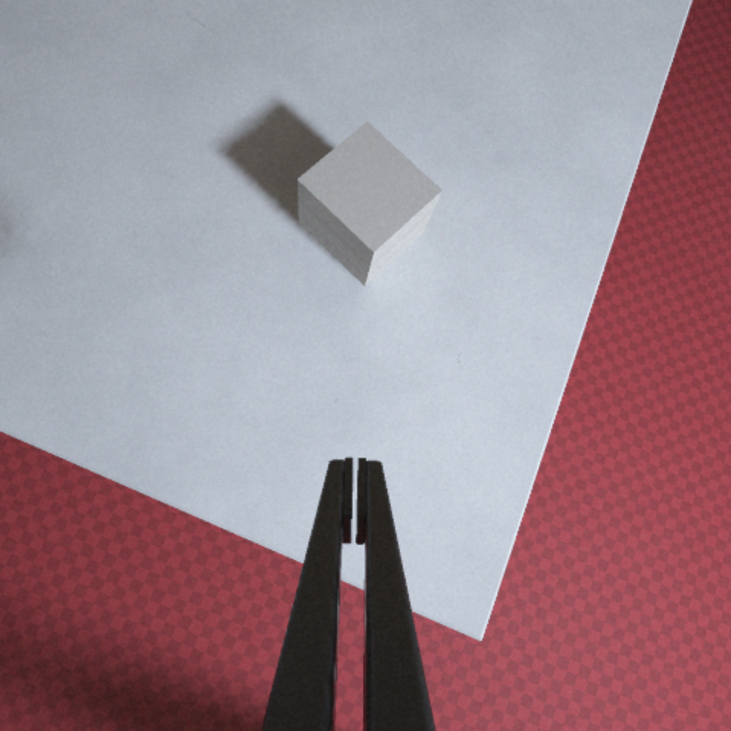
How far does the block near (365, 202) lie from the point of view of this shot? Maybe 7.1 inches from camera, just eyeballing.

~11.2 inches

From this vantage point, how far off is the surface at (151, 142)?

~13.1 inches

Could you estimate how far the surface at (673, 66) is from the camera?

~48.5 inches

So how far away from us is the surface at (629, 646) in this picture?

~36.1 inches

